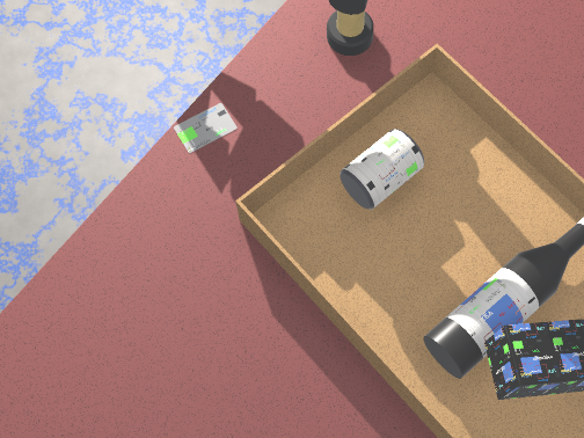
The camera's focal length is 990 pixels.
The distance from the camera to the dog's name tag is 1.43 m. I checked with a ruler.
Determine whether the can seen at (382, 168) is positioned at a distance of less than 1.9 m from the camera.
yep
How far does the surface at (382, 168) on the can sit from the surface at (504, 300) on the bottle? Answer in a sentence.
In the real scene, the surface at (504, 300) on the bottle and the surface at (382, 168) on the can are separated by 0.26 m, point to point.
